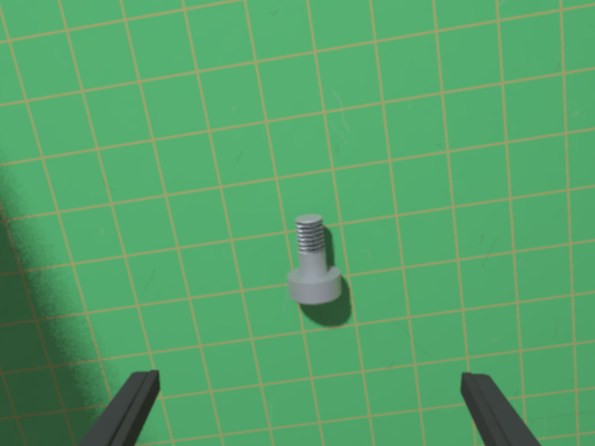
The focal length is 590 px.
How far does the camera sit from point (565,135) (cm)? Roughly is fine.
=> about 24 cm
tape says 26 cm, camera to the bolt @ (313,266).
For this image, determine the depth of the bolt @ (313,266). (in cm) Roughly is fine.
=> 26 cm
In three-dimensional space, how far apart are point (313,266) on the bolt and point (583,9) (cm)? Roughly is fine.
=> about 16 cm
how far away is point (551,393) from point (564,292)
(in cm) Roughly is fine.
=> about 5 cm
